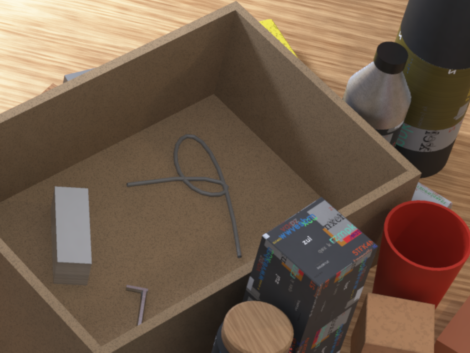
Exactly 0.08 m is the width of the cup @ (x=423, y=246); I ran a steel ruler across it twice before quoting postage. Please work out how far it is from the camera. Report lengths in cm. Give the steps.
Real size: about 8.0 cm (as stated)
Edges: (381, 241), (463, 264)
Apparent size = sqrt((463 - 381)^2 + (264 - 241)^2) = 85 px
Focal length: about 2130 px
Distance from the camera = focal length * real size / apparent size = 2130 * 8.0 / 85 = 200.5 cm
